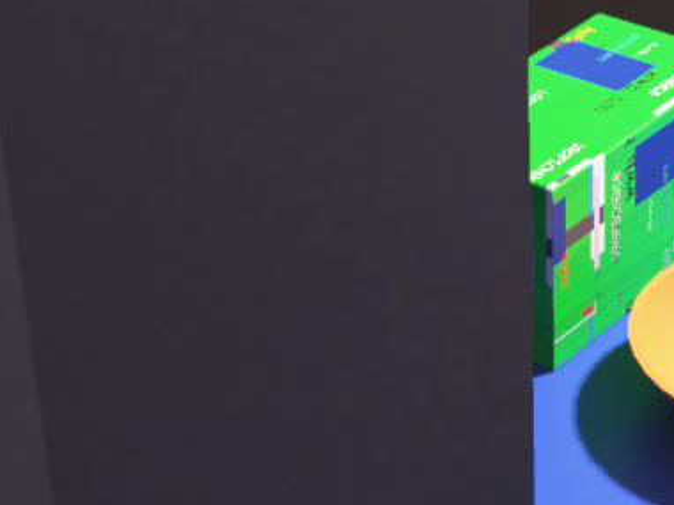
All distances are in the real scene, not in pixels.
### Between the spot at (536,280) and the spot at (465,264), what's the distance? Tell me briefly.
About 146 mm apart.

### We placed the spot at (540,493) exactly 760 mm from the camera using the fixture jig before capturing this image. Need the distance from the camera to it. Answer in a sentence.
The depth is 760 mm.

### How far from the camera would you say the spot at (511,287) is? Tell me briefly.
Depth: 692 mm.

